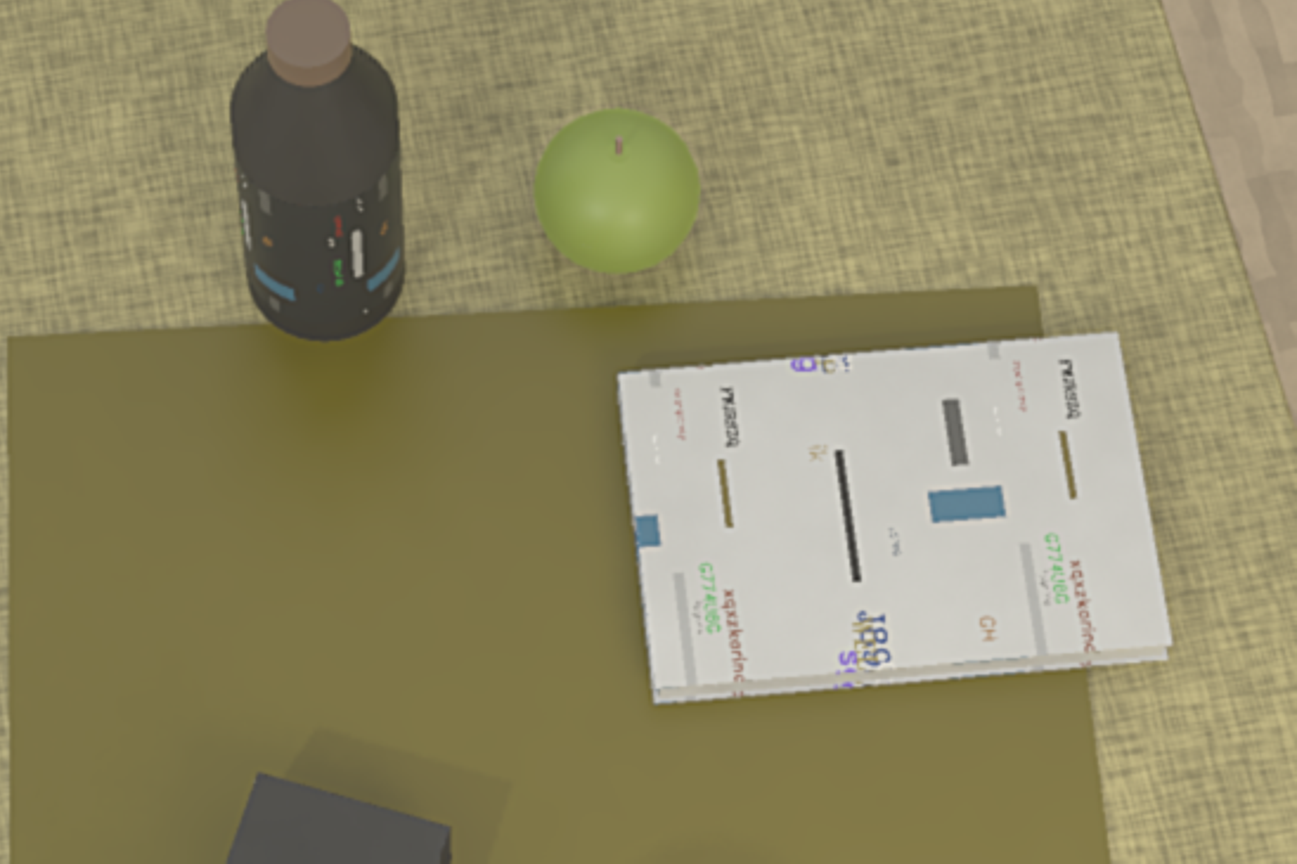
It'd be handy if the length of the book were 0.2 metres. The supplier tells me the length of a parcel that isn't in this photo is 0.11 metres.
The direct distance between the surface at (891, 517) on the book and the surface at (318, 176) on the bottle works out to 0.25 metres.
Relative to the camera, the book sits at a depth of 1.68 metres.
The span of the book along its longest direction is 0.19 metres.
